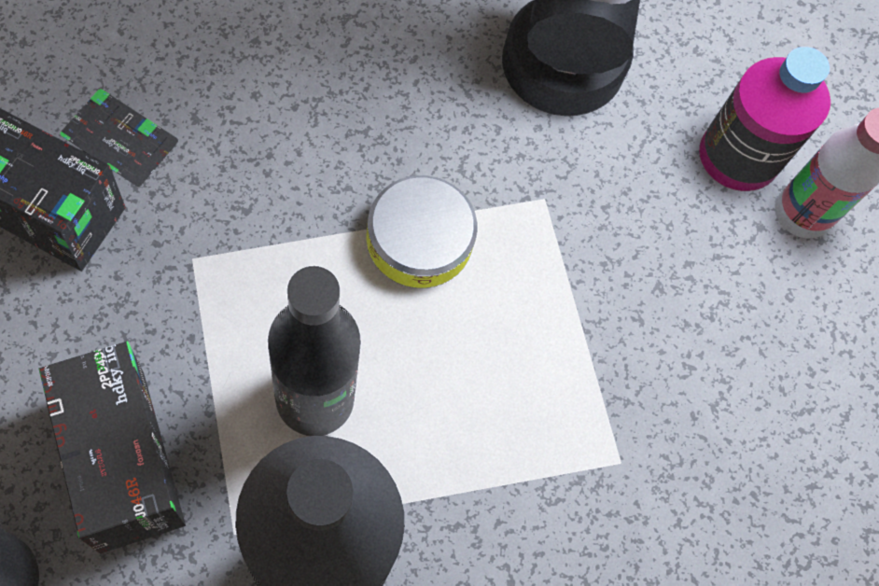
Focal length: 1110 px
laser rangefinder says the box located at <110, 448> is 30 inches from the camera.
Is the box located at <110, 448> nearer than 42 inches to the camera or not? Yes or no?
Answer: Yes
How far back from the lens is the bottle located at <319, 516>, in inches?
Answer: 20.1
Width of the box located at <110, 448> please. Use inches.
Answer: 2.7
